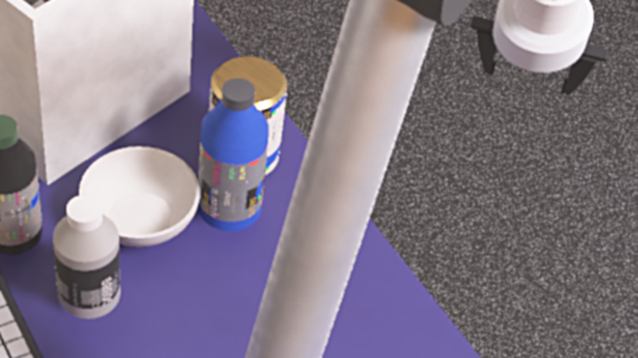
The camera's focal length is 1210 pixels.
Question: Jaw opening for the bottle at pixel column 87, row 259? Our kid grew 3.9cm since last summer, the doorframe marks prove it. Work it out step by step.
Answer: Depth: about 106.9 cm
Edges: (55, 258), (118, 255)
Size in the image = sqrt((118 - 55)^2 + (258 - 255)^2) = 63 px
Actual size = depth * size in the image / focal length = 106.9 * 63 / 1210 = 5.6 cm
